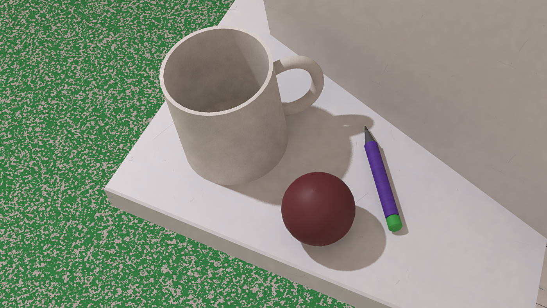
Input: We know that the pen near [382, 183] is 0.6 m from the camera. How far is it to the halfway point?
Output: 0.3 m
